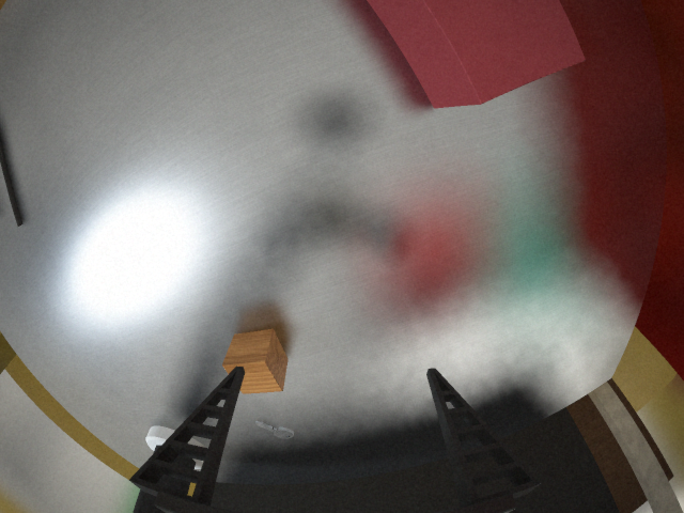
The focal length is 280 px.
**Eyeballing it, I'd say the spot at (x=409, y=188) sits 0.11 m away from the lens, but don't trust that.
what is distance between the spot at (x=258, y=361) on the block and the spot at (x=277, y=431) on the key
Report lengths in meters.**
They're about 0.14 m apart.

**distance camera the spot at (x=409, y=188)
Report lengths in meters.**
Maybe 0.14 m.

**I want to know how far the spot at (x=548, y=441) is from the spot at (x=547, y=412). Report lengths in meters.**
They're about 0.252 m apart.

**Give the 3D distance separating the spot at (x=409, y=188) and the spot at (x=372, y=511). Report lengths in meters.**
Roughly 0.61 m in a straight line.

